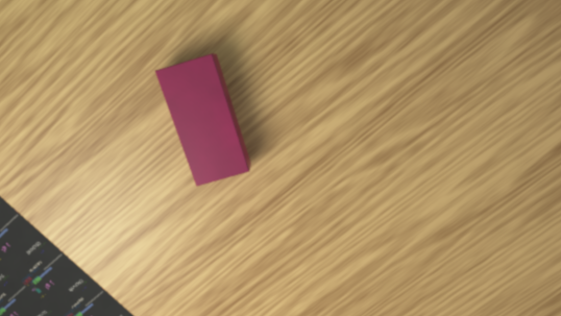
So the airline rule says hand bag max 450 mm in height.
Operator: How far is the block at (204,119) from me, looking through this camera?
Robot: Around 351 mm.
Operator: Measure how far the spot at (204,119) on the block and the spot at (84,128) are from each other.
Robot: Around 127 mm.
